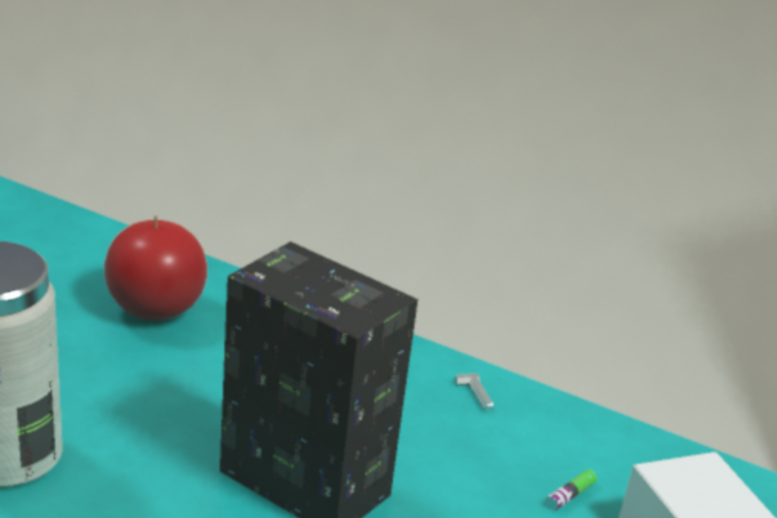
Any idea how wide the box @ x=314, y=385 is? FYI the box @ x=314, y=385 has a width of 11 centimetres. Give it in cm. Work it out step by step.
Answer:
Actual size ~ 11.0 cm (your figure)
Answer: 11.0 cm
